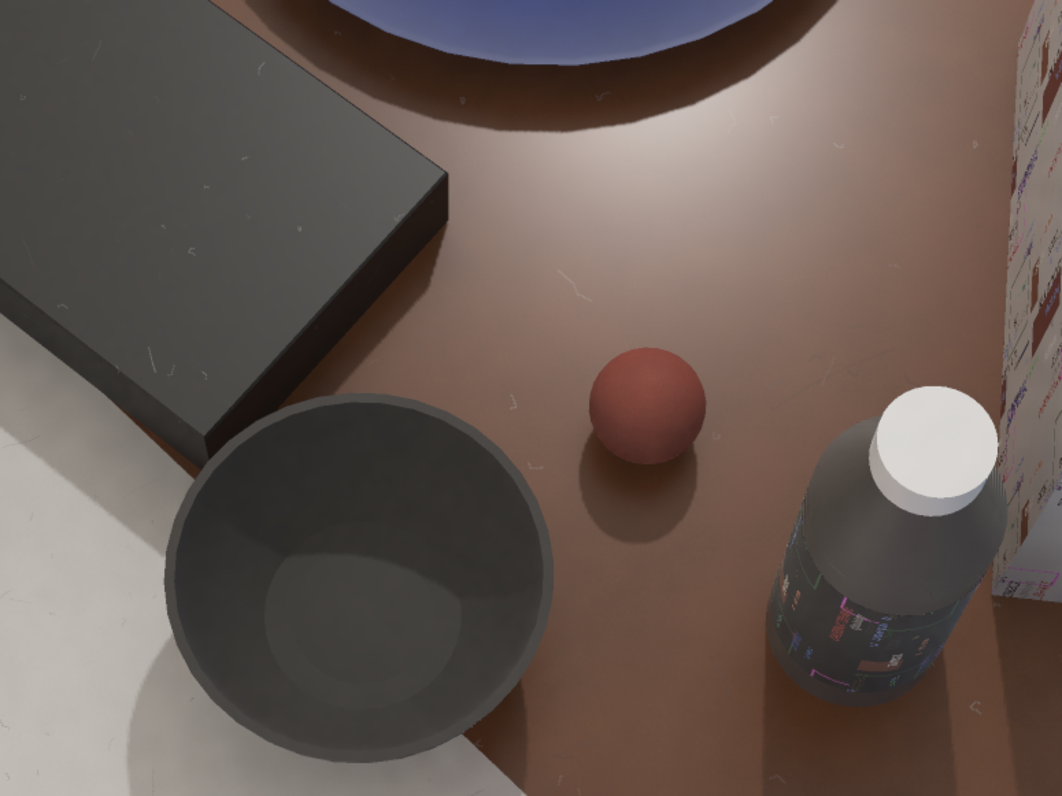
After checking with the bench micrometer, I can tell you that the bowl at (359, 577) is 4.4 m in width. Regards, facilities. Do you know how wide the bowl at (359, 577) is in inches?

That 4.4 m doesn't fit this picture. I'd estimate 4.4 inches.

